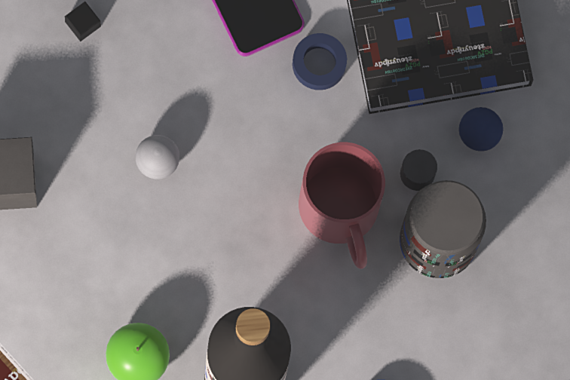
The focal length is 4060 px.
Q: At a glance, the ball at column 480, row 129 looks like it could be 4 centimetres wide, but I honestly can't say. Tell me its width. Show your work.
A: Distance from the camera ≈ 391.3 cm
Endpoints: (465, 113), (496, 144)
Apparent size = √((496 − 465)² + (144 − 113)²) = 44 px
True size = distance from the camera × apparent size ÷ focal length = 391.3 × 44 ÷ 4060 = 4.2 cm
